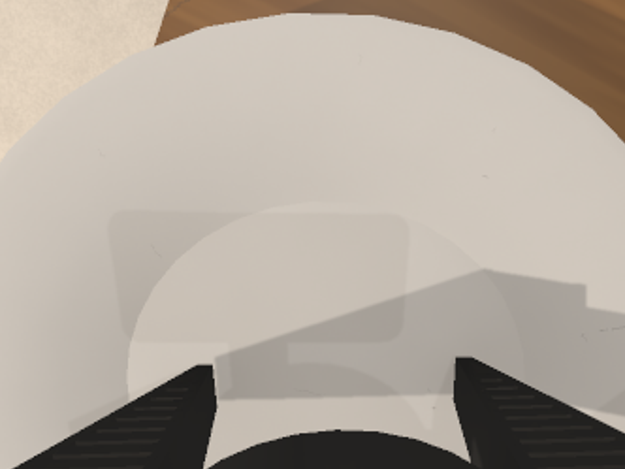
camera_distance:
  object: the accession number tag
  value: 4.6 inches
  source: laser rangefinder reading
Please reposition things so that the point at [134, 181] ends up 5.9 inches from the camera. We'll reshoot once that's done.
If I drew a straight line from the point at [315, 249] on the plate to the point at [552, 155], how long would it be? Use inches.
Taking depth into account, the point at [315, 249] on the plate and the point at [552, 155] are 2.3 inches apart.
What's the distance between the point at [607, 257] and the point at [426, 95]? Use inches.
Measured point to point, the point at [607, 257] and the point at [426, 95] are 2.3 inches apart.
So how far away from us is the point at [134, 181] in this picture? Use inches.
Seen from the camera, the point at [134, 181] lies at a depth of 5.5 inches.
